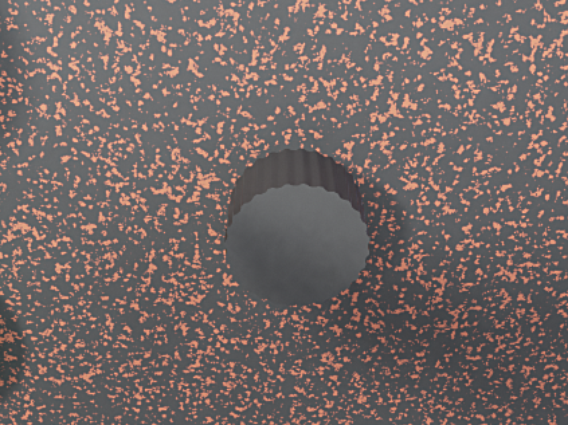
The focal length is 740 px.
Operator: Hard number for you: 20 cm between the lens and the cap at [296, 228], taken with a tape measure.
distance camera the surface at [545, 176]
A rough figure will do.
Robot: approx. 22 cm
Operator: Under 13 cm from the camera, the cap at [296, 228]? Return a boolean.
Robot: false
